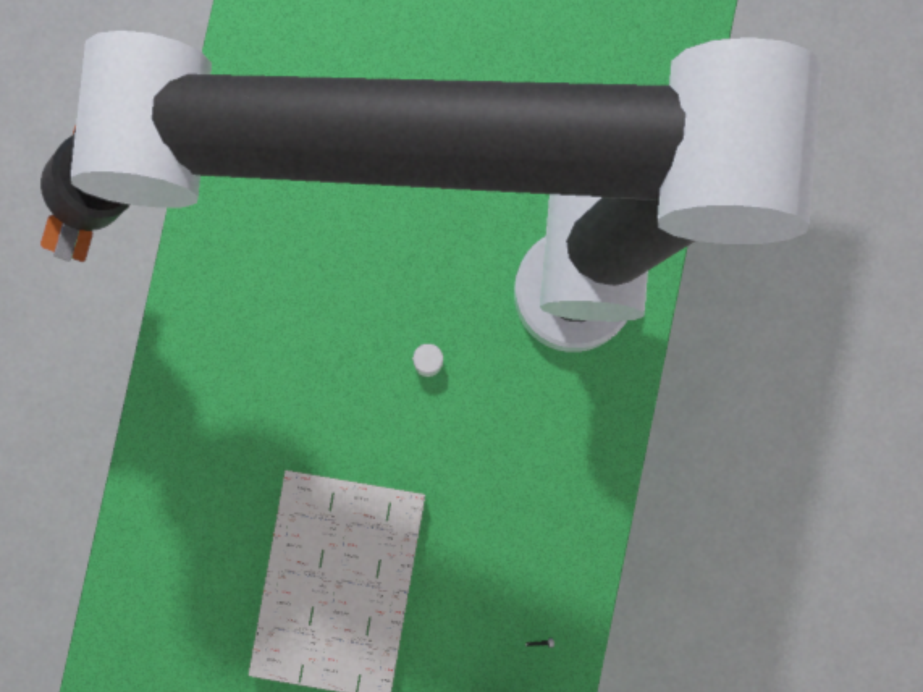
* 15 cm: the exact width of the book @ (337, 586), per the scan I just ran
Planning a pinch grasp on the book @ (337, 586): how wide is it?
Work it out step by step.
Actual span = 15.0 cm (from the question)
So the width is 15.0 cm.
